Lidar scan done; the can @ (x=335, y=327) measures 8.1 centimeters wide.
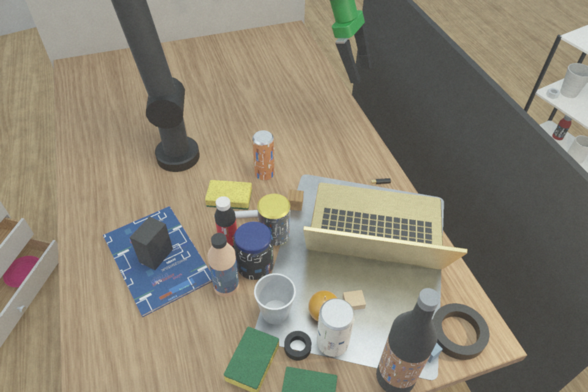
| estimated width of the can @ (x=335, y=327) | 8.1 centimeters |
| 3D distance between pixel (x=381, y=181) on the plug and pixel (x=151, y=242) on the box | 77.8 centimeters |
